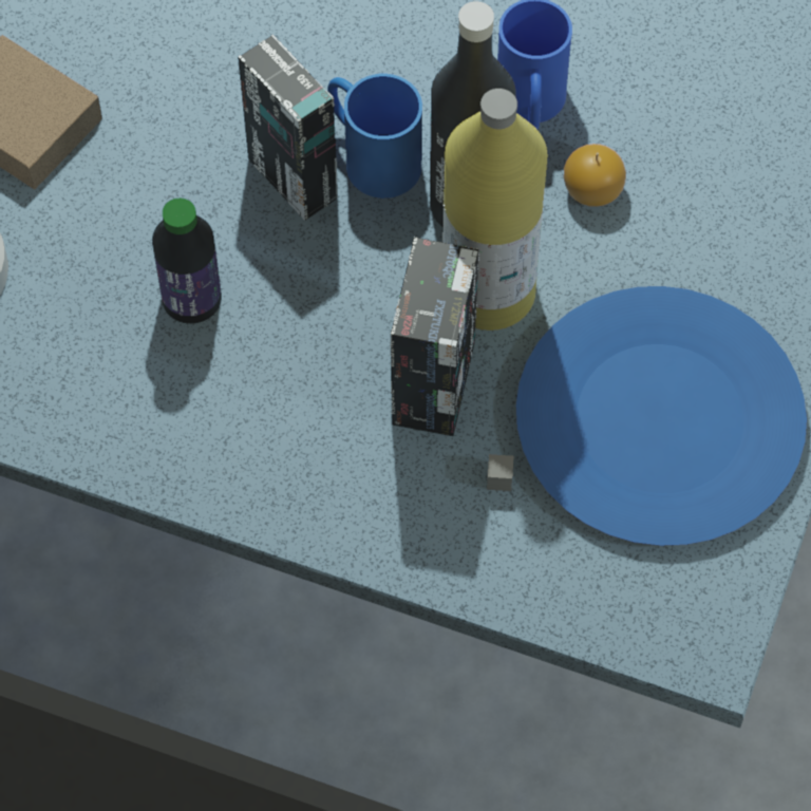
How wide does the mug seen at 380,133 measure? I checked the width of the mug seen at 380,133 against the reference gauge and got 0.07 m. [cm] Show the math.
Actual size = 7.0 cm (from the question)
There's nothing to calculate: the width is 7.0 cm.
